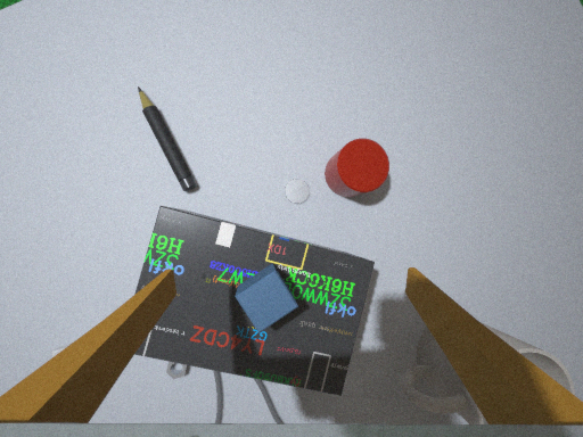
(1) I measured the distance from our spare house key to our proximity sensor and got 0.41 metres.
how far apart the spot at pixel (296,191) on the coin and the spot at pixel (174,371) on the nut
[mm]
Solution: 197
